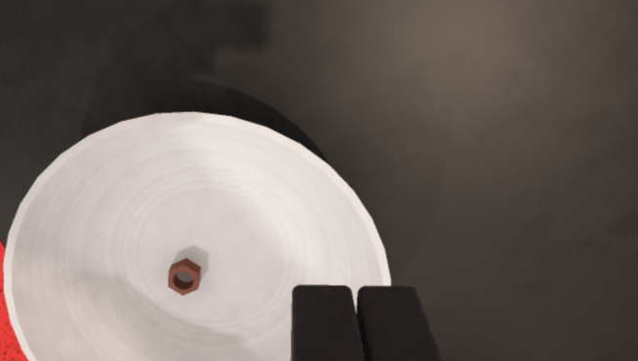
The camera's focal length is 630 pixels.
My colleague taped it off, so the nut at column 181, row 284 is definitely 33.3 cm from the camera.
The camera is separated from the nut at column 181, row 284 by 33.3 cm.
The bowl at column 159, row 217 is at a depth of 32.4 cm.
